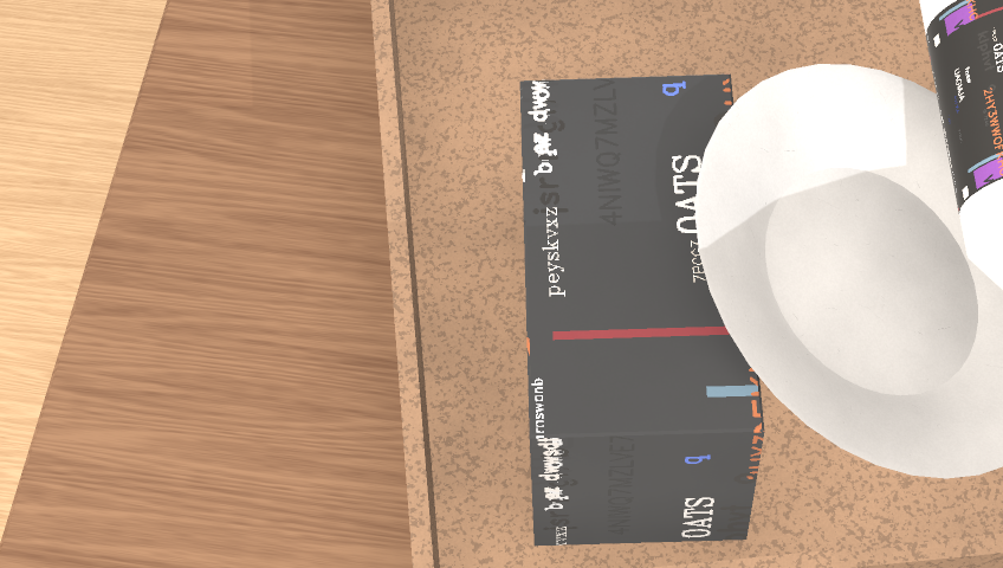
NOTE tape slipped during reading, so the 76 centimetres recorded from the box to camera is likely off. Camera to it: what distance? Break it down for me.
True size ≈ 15.0 cm
Edges: (634, 77), (650, 543)
Size in the image = √((650 − 634)² + (543 − 77)²) = 466 px
Focal length ≈ 2060 px
Distance = focal length × true size ÷ size in the image = 2060 × 15.0 ÷ 466 = 66.3 cm
